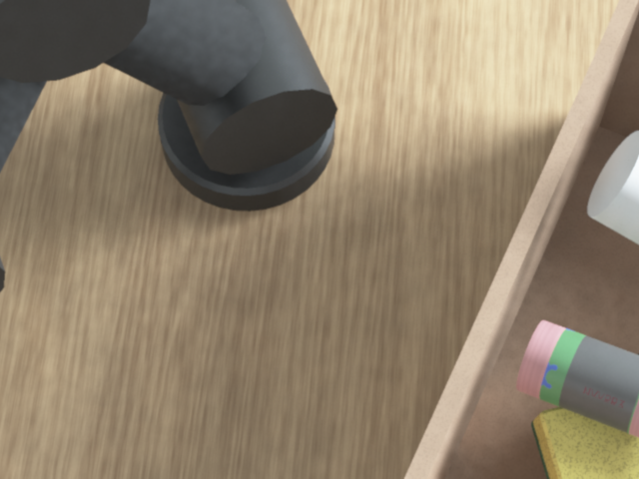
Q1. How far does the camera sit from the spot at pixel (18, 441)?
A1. 1071 millimeters

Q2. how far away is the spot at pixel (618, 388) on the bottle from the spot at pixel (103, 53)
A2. 364 millimeters

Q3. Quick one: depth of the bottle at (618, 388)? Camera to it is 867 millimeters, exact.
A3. 867 millimeters

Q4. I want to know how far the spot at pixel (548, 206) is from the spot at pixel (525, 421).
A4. 215 millimeters

